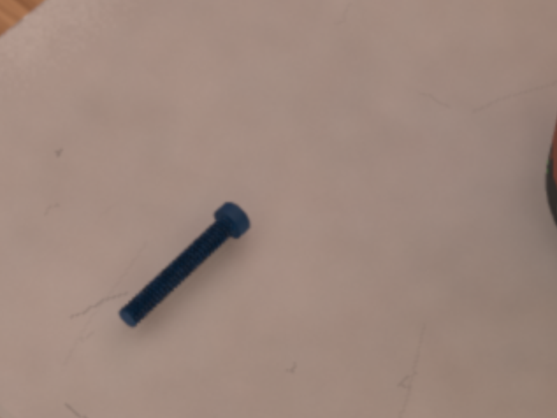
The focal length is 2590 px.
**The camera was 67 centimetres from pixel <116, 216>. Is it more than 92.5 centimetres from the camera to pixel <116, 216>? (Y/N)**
N

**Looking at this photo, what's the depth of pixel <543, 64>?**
roughly 70.1 centimetres

